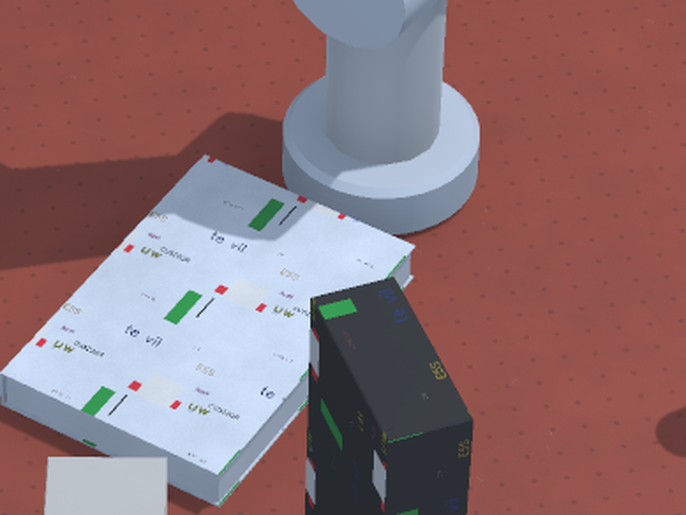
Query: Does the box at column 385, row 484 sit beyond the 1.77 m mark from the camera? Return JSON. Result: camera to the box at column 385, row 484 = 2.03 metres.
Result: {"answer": true}
